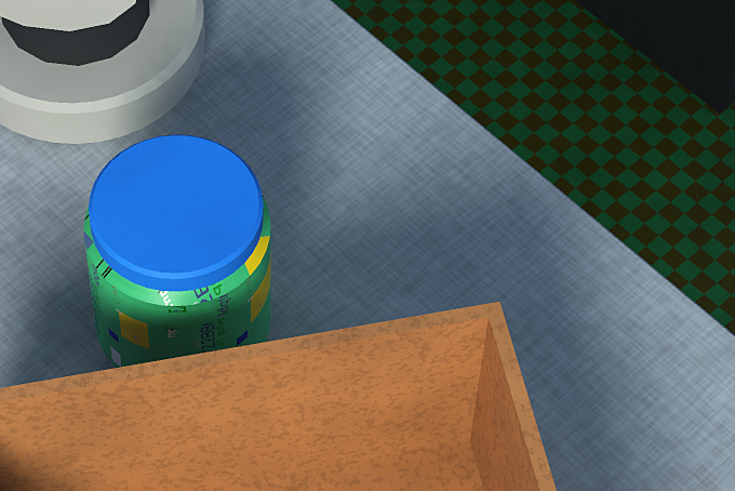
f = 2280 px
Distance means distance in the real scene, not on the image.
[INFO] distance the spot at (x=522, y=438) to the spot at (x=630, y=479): 14 cm
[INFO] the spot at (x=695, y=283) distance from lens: 217 cm
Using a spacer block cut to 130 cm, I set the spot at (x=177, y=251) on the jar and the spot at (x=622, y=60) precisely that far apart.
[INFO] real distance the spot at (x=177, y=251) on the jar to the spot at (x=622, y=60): 130 cm
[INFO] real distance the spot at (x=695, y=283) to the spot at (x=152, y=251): 117.1 cm
